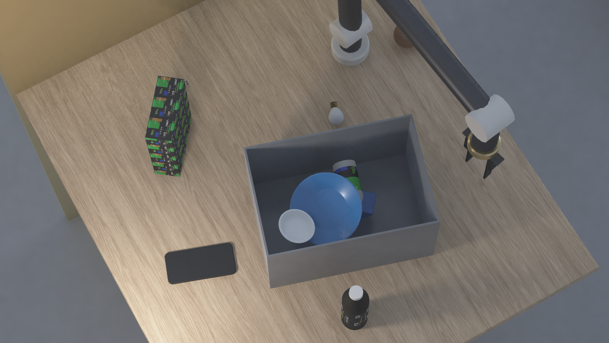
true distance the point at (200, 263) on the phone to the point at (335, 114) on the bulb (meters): 0.47
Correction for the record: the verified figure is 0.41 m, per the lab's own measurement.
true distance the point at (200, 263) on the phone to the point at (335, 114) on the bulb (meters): 0.41
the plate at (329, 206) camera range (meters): 2.86
